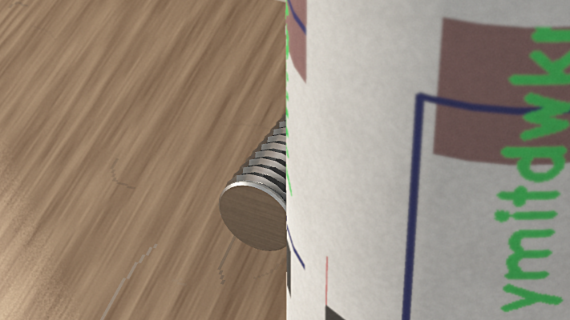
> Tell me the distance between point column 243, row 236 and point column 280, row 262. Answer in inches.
About 0.7 inches.
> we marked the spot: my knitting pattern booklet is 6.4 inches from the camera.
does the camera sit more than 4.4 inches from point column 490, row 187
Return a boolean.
True
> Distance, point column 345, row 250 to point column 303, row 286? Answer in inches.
About 0.6 inches.
